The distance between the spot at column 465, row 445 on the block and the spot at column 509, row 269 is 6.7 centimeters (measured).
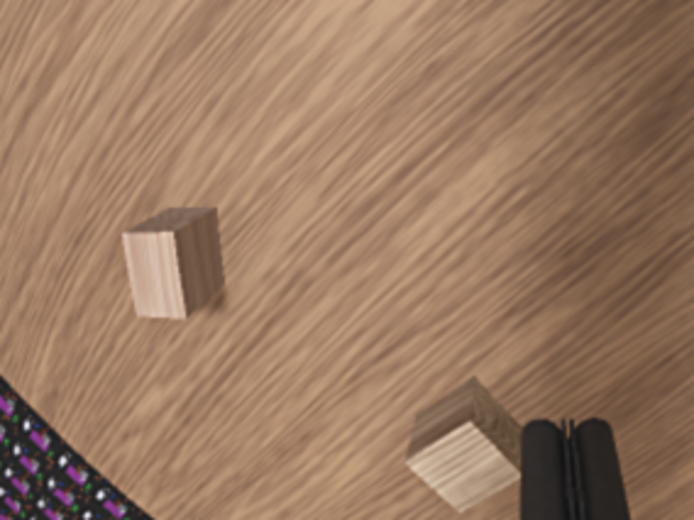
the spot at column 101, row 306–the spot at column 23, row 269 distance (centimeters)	5.4
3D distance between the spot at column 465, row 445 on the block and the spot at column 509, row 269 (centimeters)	6.7
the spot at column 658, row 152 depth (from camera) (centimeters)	17.8
